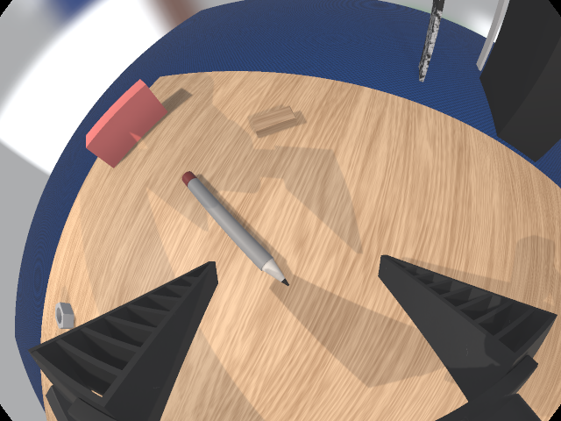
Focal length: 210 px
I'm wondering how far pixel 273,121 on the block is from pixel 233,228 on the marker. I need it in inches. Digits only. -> 3.7
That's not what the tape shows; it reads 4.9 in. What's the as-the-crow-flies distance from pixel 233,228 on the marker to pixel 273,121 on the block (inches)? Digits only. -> 4.9
